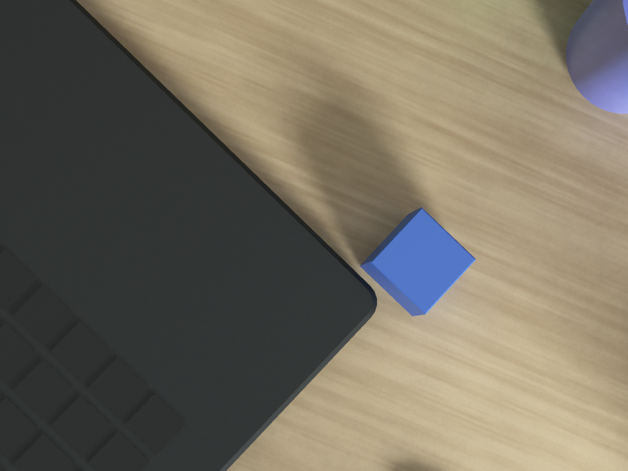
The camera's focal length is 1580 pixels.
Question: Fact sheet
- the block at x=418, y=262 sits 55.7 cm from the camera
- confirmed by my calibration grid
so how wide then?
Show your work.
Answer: Distance ≈ 55.7 cm (given)
Edge pixels: (389, 235), (447, 290)
Span in the image = sqrt((447 - 389)^2 + (290 - 235)^2) = 80 px
True span = distance * span in the image / focal length = 55.7 * 80 / 1580 = 2.8 cm
